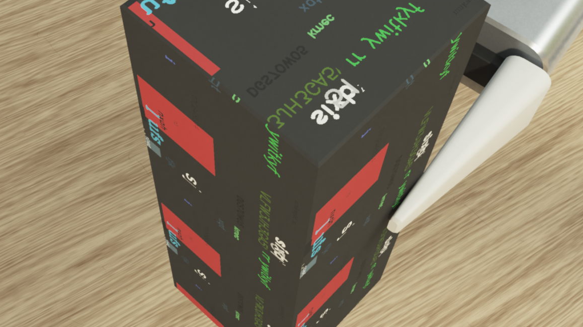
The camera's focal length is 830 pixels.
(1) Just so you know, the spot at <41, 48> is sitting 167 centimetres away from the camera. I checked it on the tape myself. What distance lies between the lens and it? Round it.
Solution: 167 centimetres
